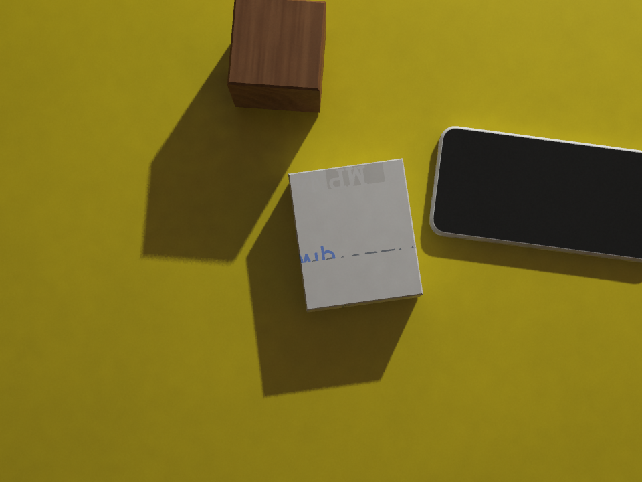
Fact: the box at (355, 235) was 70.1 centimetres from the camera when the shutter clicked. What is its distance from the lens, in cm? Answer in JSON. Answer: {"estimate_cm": 70.1}
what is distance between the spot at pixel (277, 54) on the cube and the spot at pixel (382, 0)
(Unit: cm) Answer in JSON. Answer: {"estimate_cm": 12.1}
